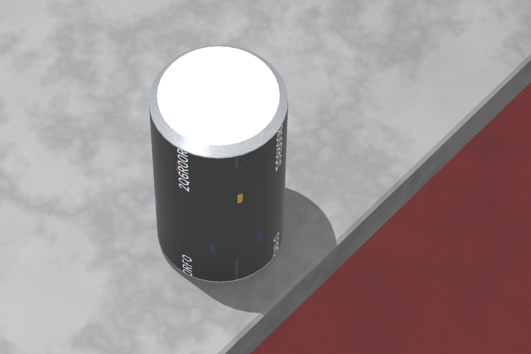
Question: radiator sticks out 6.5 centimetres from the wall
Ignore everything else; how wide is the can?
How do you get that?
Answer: Distance ~ 93.1 cm
Edges: (153, 163), (285, 163)
Size in pixels = 285 - 153 = 132 px
Focal length ~ 1920 px
Real size = distance * size in pixels / focal length = 93.1 * 132 / 1920 = 6.4 cm
